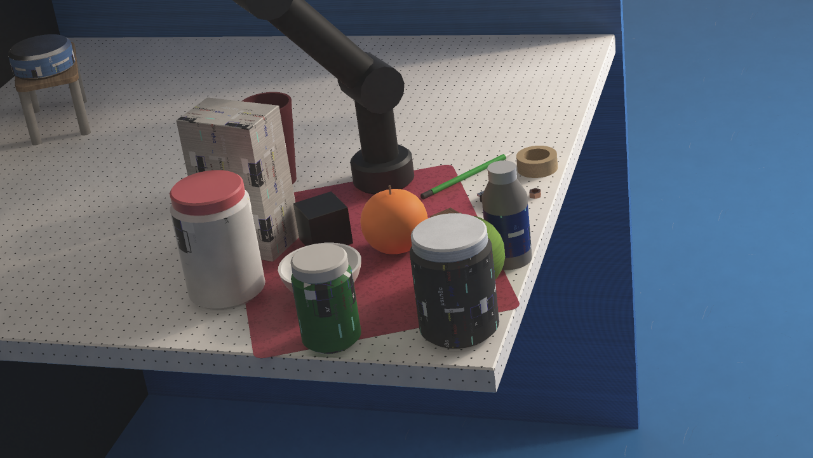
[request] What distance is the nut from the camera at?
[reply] 1.7 meters
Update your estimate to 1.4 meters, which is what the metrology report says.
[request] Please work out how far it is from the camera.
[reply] 1.4 meters
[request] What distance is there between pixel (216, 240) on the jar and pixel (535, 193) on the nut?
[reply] 0.3 meters
